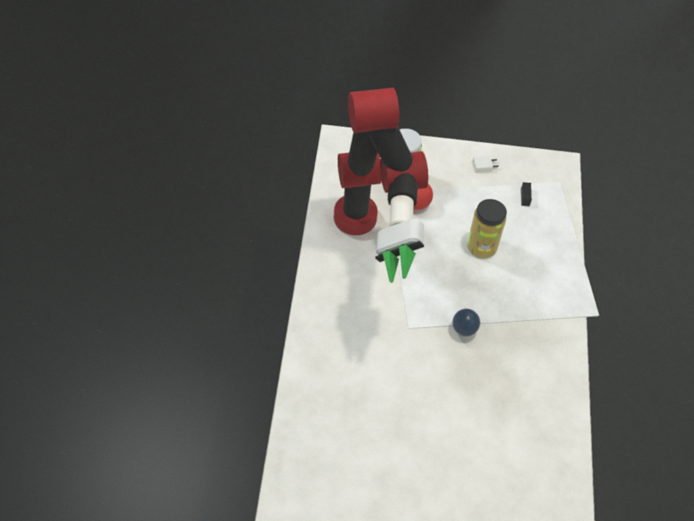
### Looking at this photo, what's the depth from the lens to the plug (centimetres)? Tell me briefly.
About 219 cm from the camera.

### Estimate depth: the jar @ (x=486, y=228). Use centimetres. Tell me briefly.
About 197 cm.

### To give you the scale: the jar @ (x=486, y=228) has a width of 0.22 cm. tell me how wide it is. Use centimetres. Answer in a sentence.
0.22 cm can't be right. It looks like about 6 cm.

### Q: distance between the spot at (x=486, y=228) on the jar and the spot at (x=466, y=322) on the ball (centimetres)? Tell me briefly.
Somewhere around 21 cm.

